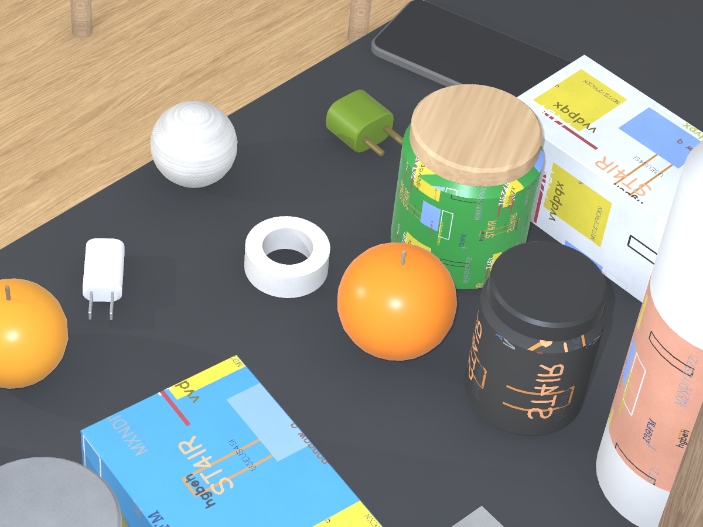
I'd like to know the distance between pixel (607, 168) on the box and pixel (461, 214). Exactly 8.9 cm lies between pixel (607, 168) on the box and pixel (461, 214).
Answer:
8.9 cm
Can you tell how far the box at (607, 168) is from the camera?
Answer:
91.1 cm
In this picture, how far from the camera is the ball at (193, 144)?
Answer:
93.2 cm
